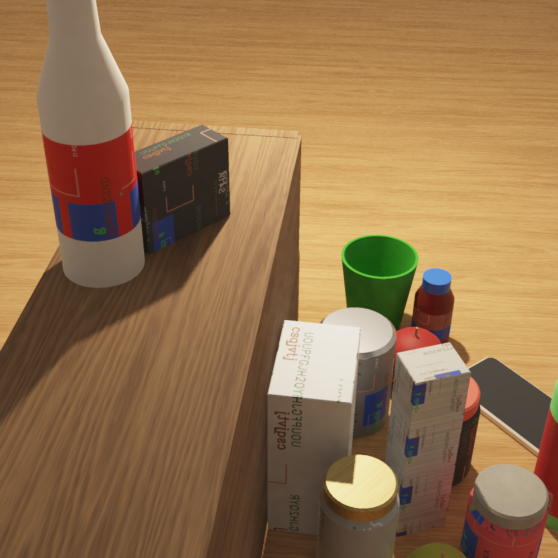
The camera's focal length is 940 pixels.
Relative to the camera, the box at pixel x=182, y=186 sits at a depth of 70.4 cm.
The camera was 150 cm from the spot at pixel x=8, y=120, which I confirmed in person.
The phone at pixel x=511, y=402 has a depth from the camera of 97.6 cm.
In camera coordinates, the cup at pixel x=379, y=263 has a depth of 108.3 cm.
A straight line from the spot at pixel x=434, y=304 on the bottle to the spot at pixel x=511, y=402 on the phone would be 13 cm long.
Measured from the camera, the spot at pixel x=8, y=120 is 150 cm away.
